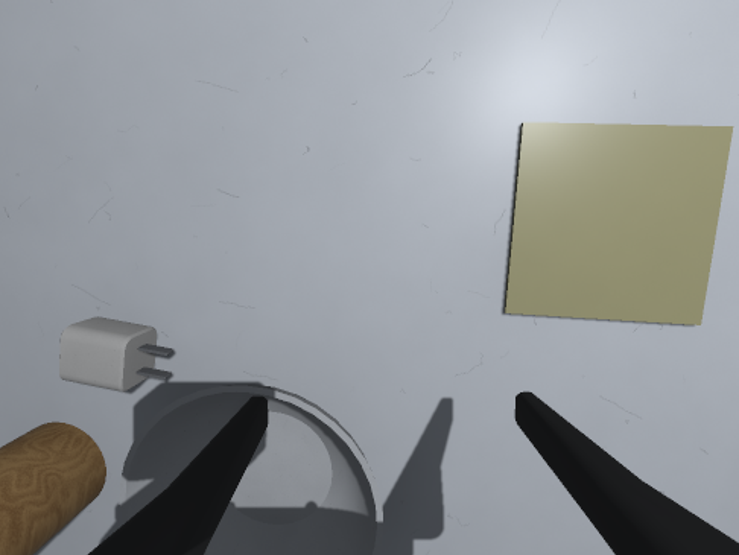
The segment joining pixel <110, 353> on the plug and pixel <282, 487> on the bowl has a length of 113 mm.
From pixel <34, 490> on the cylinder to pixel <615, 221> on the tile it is 301 mm.
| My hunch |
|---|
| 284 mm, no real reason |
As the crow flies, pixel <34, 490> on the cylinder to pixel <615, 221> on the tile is 301 mm.
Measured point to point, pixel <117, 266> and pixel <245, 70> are 122 mm apart.
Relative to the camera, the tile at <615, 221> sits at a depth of 182 mm.
